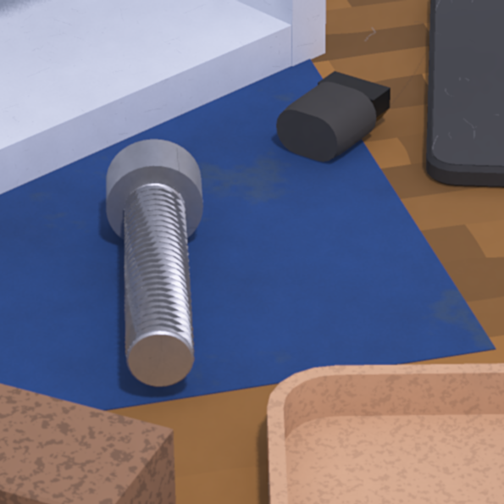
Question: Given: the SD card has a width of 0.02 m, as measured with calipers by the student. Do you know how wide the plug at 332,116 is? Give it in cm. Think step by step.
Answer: Distance from the camera ≈ 73.2 cm
Edges: (314, 88), (357, 142)
Span in pixels = sqrt((357 - 314)^2 + (142 - 88)^2) = 69 px
Focal length ≈ 2120 px
Real span = distance from the camera * span in pixels / focal length = 73.2 * 69 / 2120 = 2.4 cm
